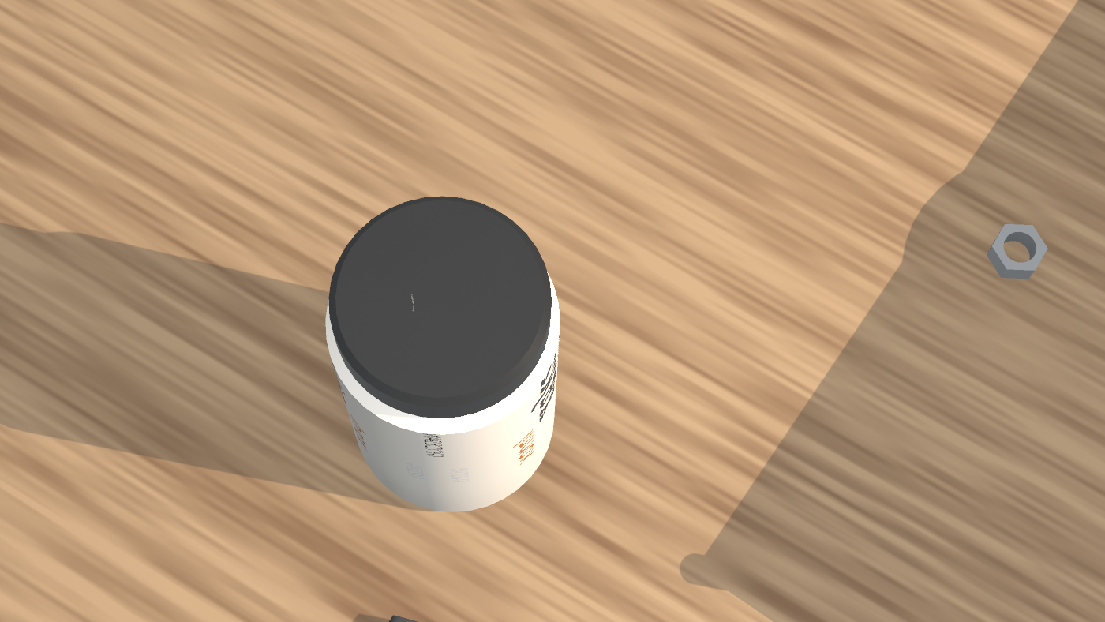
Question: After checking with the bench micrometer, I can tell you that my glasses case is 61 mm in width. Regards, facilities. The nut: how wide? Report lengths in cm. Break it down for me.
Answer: Depth ≈ 63.1 cm
Edge pixels: (995, 238), (1038, 264)
Apparent size = sqrt((1038 - 995)^2 + (264 - 238)^2) = 50 px
Focal length ≈ 1910 px
Real size = depth * apparent size / focal length = 63.1 * 50 / 1910 = 1.7 cm
